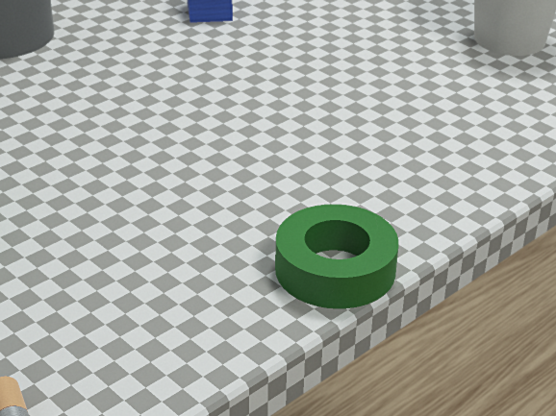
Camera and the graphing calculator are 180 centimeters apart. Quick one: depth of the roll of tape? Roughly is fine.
Around 50 centimeters

